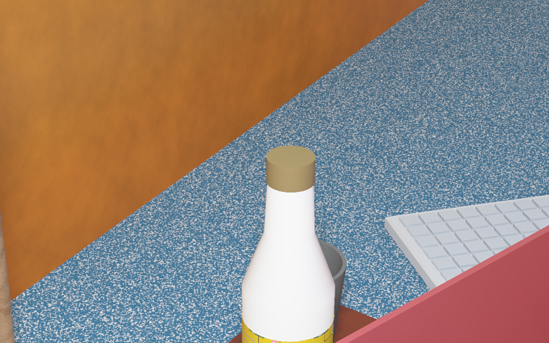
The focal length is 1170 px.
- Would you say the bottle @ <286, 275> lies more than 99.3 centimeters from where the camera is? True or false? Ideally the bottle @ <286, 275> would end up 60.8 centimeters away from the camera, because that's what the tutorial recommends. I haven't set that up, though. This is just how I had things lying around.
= false
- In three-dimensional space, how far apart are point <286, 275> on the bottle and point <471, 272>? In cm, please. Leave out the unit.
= 14.9
